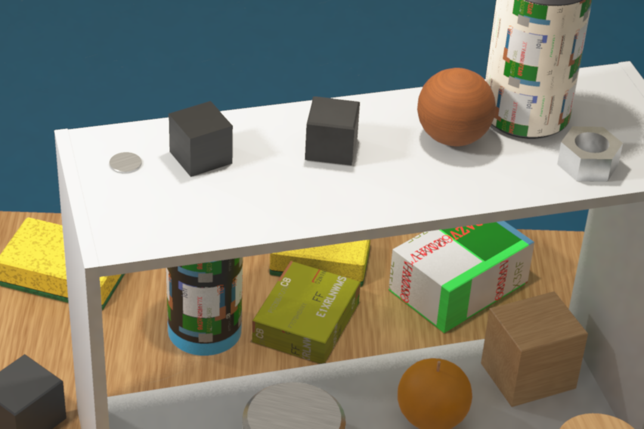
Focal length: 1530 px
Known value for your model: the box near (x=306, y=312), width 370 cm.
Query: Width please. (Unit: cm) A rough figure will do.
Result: That 370 cm doesn't fit this picture. I'd estimate 8 cm.
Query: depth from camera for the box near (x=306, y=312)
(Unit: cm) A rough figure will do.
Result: about 138 cm
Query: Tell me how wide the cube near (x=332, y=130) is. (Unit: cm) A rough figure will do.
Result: about 4 cm
